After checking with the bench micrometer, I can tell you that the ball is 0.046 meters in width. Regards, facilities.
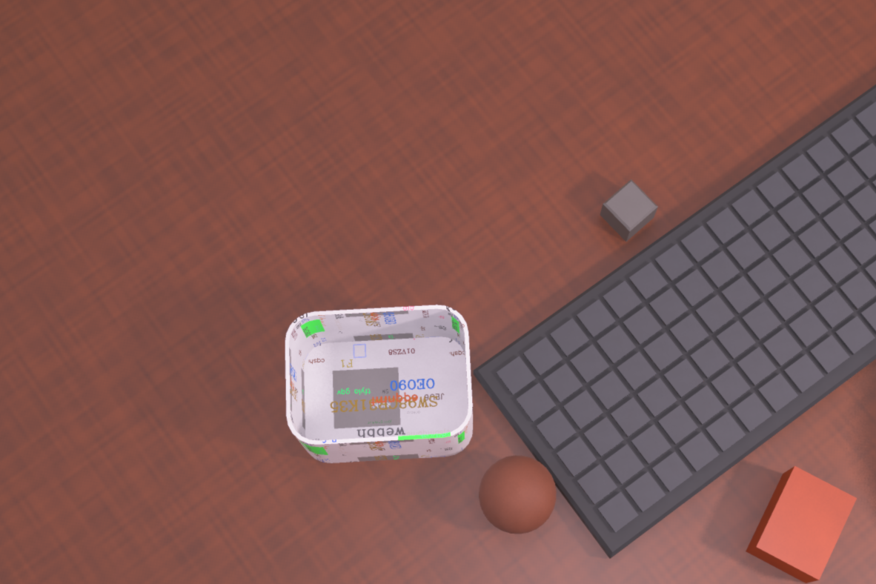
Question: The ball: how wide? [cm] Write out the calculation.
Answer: Physical size ≈ 4.6 cm (from the question)
There's nothing to calculate: the width is 4.6 cm.
